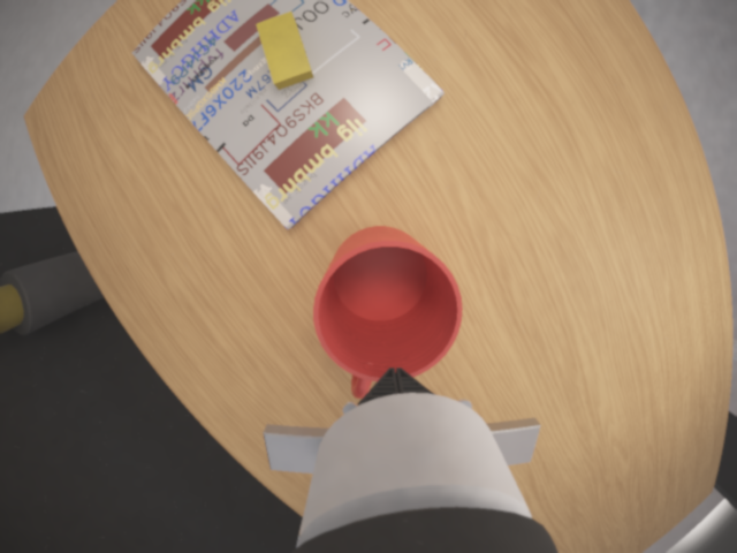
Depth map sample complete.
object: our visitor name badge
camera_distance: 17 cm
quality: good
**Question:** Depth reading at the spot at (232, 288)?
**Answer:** About 29.1 cm.

